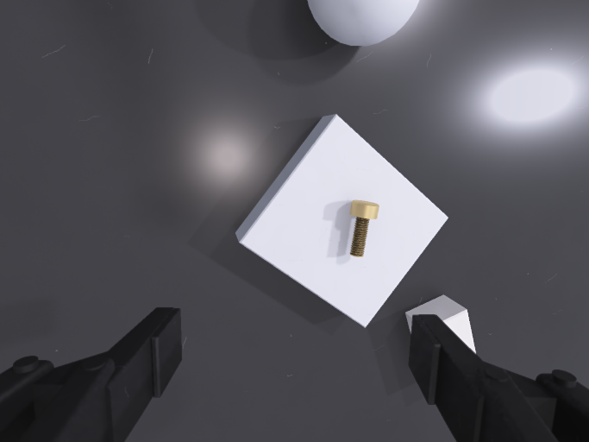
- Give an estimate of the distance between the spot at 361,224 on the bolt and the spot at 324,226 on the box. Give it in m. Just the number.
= 0.021
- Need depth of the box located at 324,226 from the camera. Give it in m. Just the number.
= 0.204
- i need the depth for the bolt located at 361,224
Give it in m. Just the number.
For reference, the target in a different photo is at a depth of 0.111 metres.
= 0.198
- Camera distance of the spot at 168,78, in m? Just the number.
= 0.189
